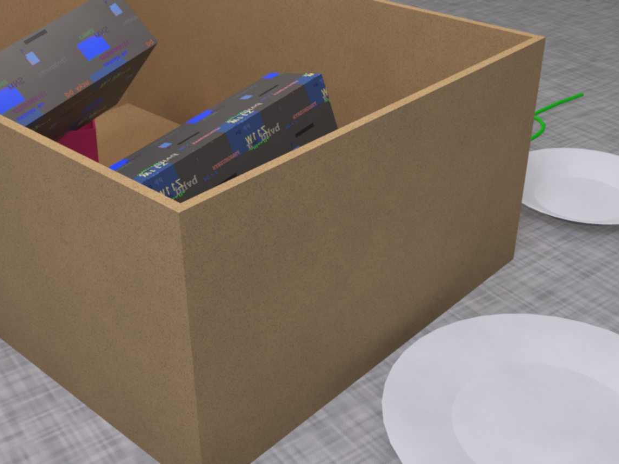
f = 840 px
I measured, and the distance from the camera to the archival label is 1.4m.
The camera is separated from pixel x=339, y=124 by 0.896m.
